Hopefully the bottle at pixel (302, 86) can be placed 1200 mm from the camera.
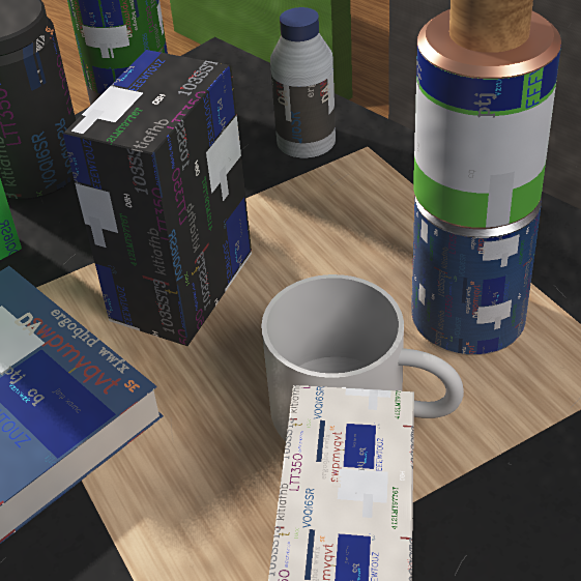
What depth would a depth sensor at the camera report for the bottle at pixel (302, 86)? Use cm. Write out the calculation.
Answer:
Physical span: about 12.3 cm
Opposite edges: (299, 7), (305, 156)
Span in the image = sqrt((305 - 299)^2 + (156 - 7)^2) = 149 px
Focal length: about 1010 px
Distance from the camera = focal length * physical span / span in the image = 1010 * 12.3 / 149 = 83.4 cm
